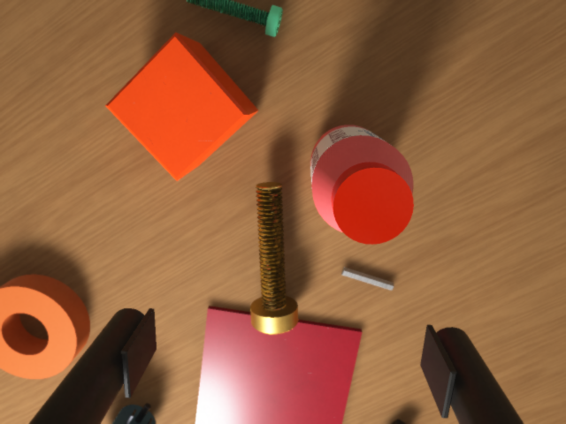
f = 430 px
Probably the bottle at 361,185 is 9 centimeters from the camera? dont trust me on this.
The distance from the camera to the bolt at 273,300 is 26 centimeters.
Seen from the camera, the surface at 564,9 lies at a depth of 23 centimeters.
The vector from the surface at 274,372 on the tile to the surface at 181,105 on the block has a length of 19 centimeters.
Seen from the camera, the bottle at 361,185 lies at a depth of 16 centimeters.
